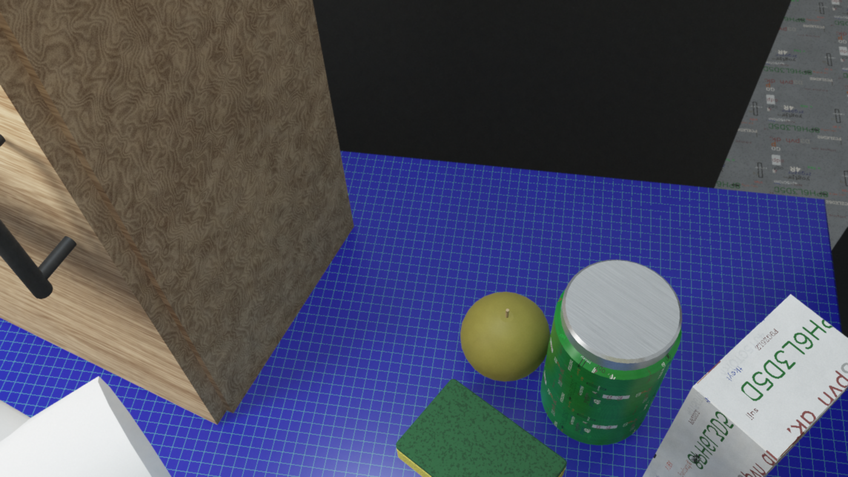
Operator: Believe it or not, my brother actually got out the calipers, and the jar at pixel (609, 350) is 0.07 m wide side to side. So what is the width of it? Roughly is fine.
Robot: 0.07 m
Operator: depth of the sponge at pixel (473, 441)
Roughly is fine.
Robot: About 0.55 m
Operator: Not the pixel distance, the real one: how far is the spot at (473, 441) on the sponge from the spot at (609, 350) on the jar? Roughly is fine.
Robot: About 0.13 m
